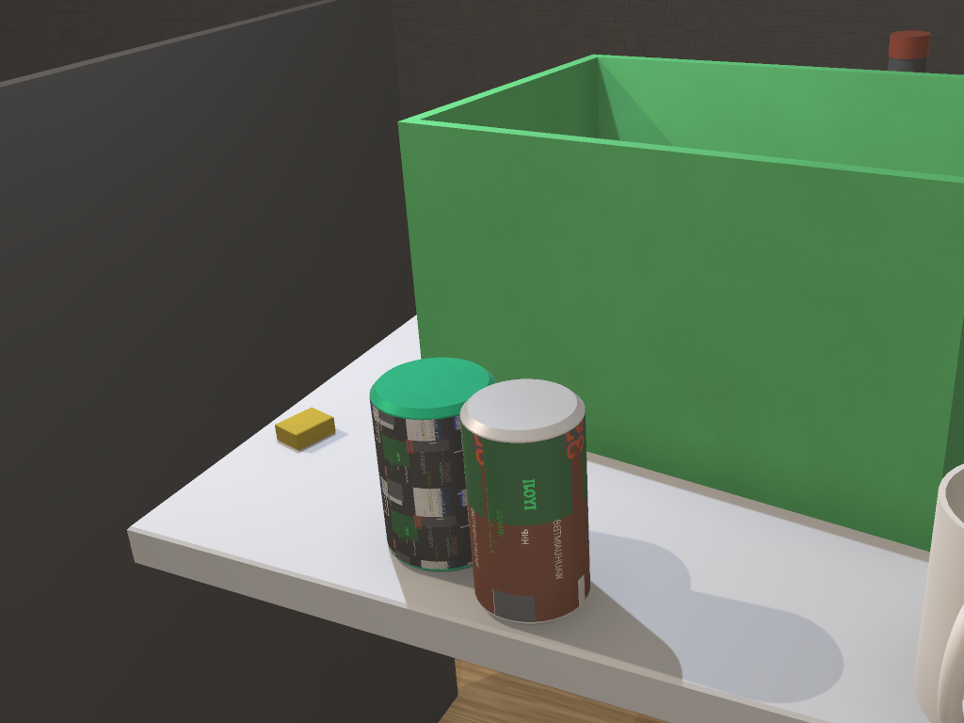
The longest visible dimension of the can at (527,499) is 13.3 cm.
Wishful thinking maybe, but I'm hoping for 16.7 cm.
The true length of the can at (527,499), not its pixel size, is 13.3 cm.
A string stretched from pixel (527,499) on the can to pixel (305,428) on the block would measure 28 cm.
